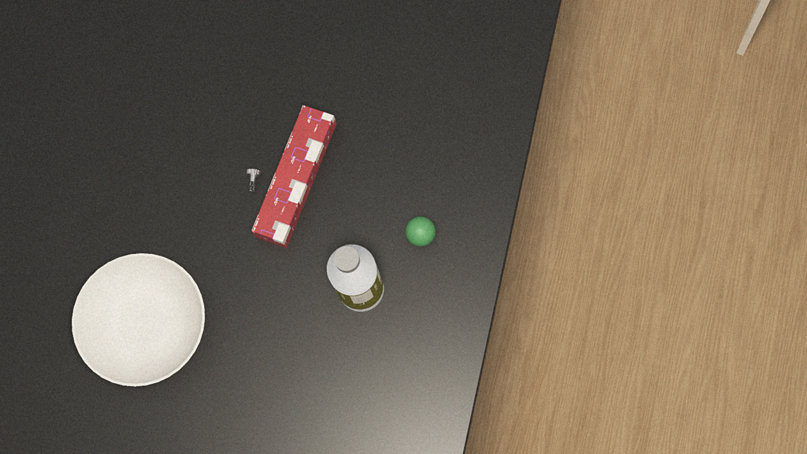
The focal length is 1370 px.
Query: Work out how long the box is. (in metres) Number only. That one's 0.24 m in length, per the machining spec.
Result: 0.24
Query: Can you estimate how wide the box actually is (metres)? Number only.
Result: 0.06
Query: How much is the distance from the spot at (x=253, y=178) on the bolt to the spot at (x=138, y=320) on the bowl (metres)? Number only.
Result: 0.31
